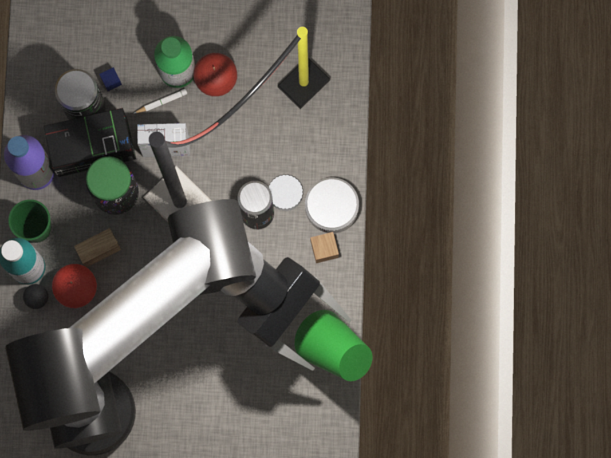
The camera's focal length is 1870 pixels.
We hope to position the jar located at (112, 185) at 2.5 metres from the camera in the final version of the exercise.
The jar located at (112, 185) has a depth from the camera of 2.88 metres.
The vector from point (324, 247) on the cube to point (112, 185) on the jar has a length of 0.35 metres.
